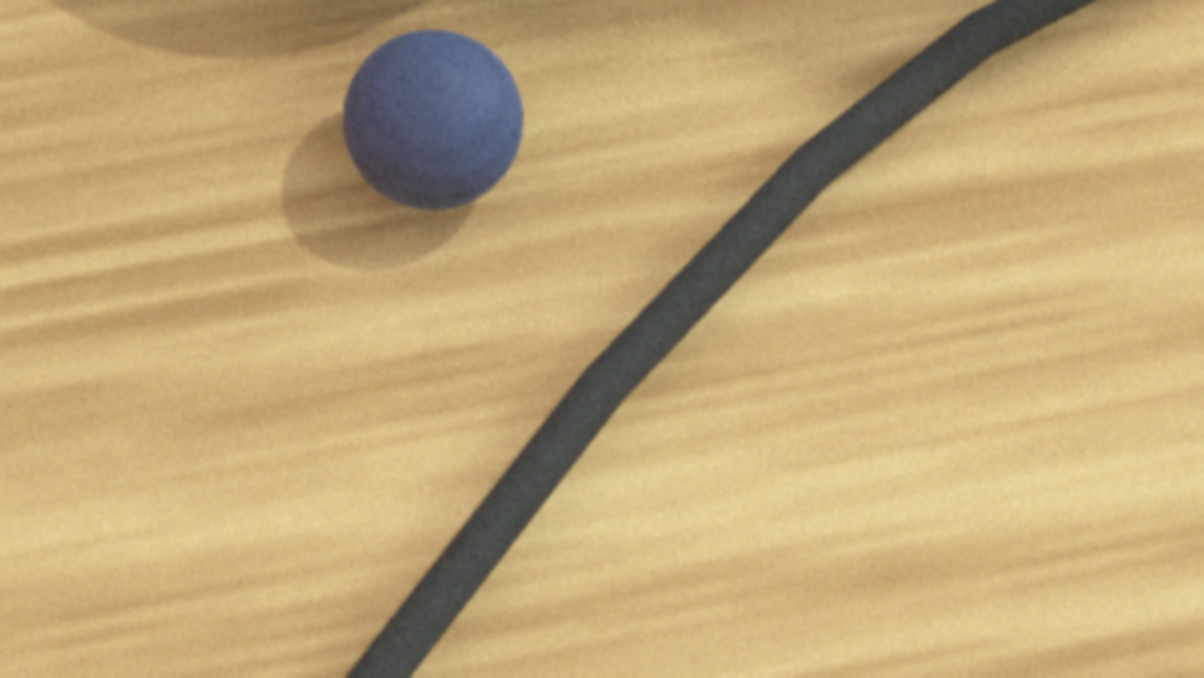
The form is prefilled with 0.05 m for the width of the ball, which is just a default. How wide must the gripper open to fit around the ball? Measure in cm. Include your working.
Depth ≈ 40.4 cm
Opposite edges: (344, 119), (522, 119)
Apparent span = 522 − 344 = 178 px
Focal length ≈ 2980 px
Real span = depth × apparent span ÷ focal length = 40.4 × 178 ÷ 2980 = 2.4 cm
